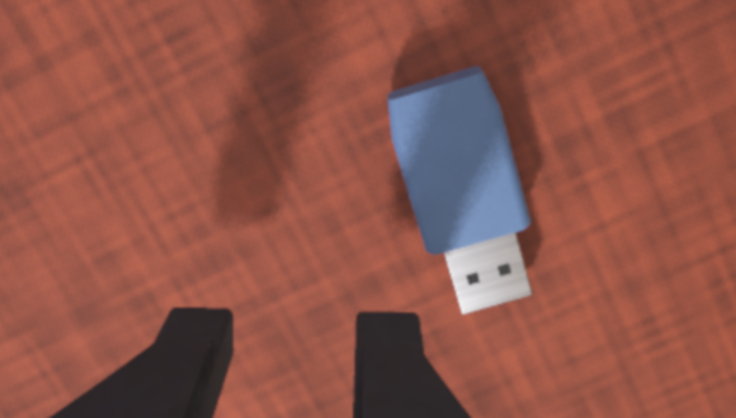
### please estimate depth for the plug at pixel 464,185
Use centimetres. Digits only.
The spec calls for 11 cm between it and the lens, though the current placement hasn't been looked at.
15.2

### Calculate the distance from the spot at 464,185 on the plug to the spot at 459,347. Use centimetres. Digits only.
3.3

